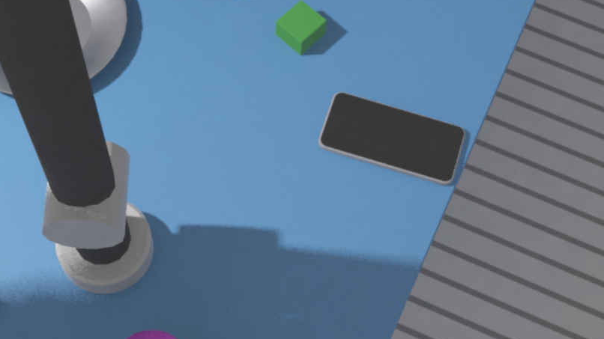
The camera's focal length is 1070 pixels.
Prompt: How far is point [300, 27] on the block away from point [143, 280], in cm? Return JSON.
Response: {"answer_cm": 34.2}

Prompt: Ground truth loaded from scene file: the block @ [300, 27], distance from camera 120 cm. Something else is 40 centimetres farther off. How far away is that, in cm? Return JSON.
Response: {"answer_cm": 160}

